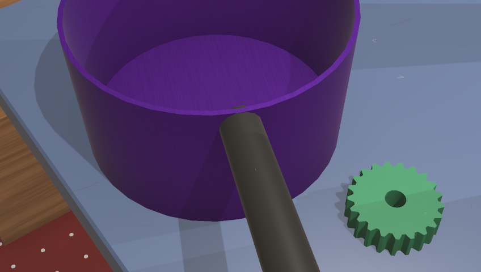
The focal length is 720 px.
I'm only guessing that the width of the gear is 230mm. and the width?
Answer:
Edge to edge, the gear spans 54mm.
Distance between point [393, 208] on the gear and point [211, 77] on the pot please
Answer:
Measured in 3D, the distance from point [393, 208] on the gear to point [211, 77] on the pot is 161mm.
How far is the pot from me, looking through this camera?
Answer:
Measured from the camera, the pot is 499mm away.
